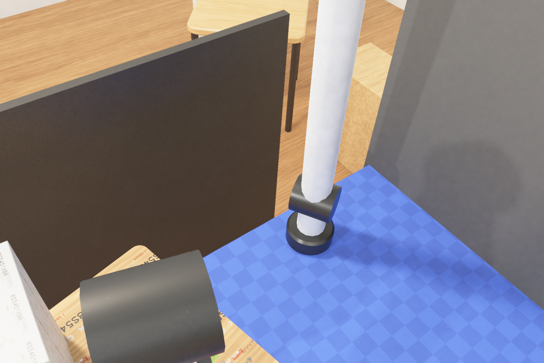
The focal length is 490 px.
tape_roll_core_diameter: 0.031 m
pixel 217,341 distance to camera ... 0.34 m
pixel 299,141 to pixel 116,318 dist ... 1.784 m
